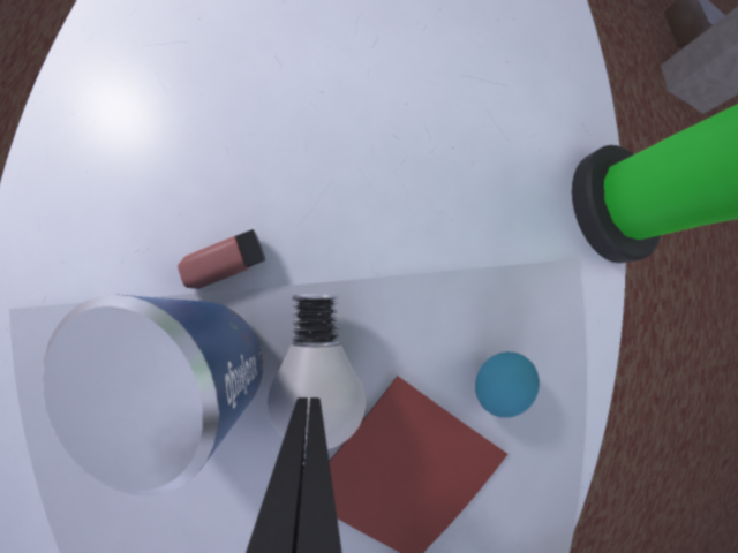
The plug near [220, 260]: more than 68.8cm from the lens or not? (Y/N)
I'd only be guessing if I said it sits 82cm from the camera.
N
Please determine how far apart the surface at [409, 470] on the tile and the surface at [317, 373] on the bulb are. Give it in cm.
approx. 10.1cm
